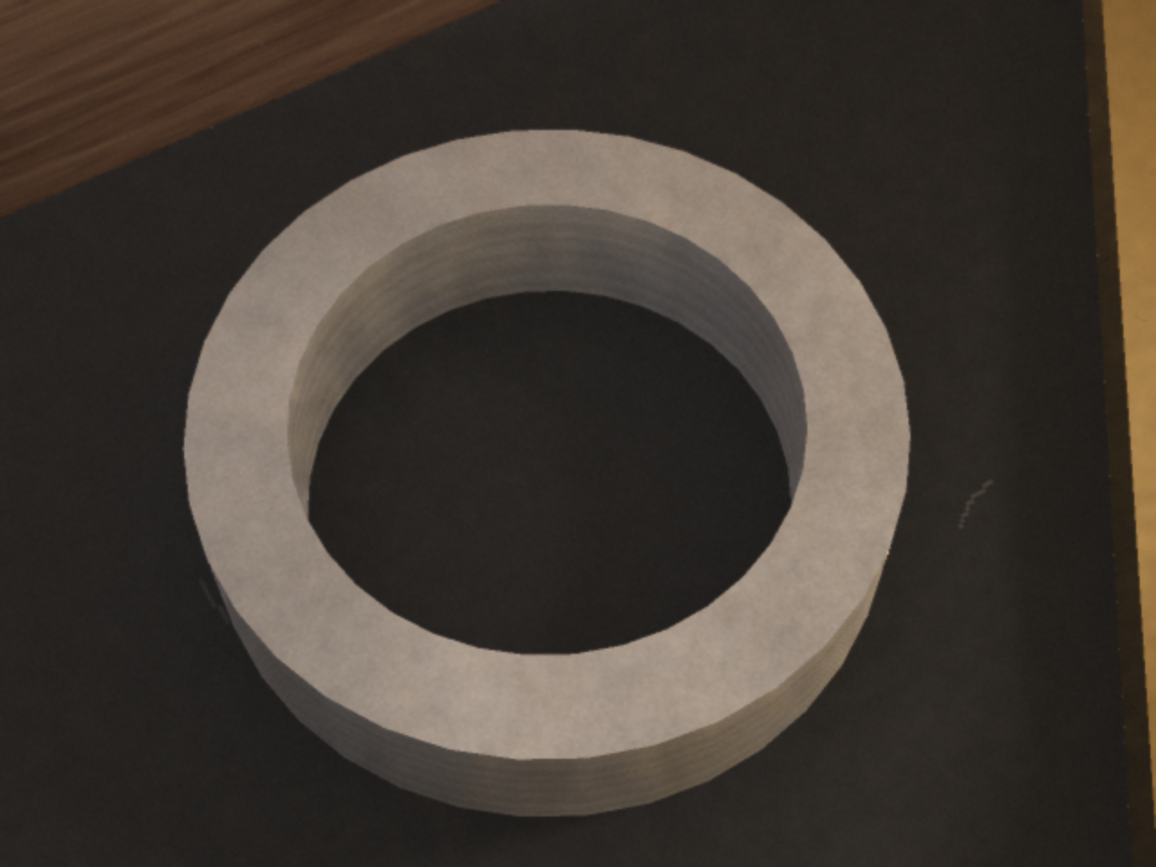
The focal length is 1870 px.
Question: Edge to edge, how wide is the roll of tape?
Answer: 10.5 centimetres

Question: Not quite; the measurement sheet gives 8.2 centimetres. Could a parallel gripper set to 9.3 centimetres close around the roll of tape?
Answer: yep

